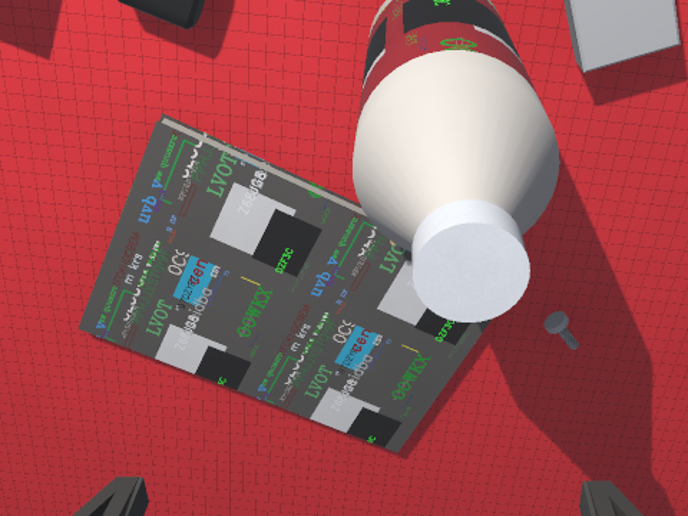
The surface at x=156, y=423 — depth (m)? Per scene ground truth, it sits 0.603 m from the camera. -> 0.603 m
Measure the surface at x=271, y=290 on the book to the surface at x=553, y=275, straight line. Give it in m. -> 0.189 m
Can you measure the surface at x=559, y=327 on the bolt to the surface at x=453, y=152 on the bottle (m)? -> 0.296 m
